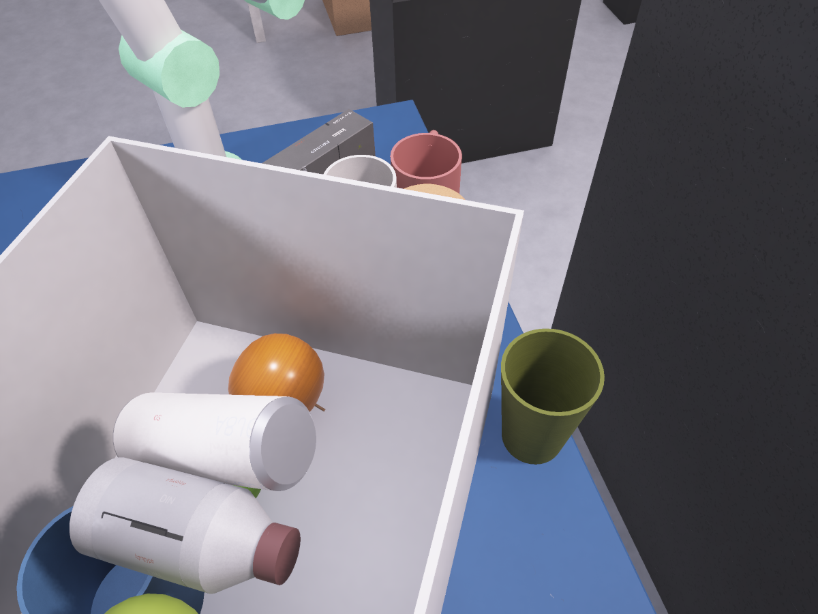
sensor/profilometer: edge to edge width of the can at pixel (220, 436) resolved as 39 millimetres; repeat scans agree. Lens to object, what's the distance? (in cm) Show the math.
Real size = 3.9 cm (as stated)
Endpoints: (212, 479), (216, 394)
Apparent size = sqrt((216 - 212)^2 + (479 - 394)^2) = 85 px
Focal length ≈ 630 px
Distance = focal length * real size / apparent size = 630 * 3.9 / 85 = 28.9 cm
